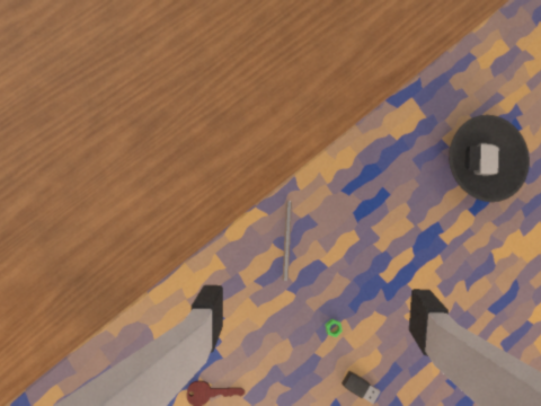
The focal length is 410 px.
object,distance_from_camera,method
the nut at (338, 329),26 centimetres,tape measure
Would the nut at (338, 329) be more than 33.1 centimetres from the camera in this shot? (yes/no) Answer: no
